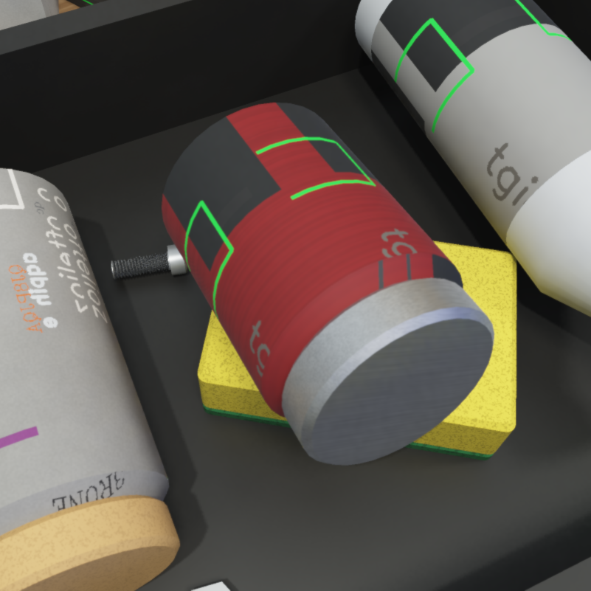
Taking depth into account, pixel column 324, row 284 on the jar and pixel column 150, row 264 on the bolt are 13.7 cm apart.
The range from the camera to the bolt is 32.8 cm.
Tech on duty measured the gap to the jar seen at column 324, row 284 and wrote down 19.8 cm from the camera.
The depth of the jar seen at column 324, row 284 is 19.8 cm.
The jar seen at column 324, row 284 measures 5.9 cm across.
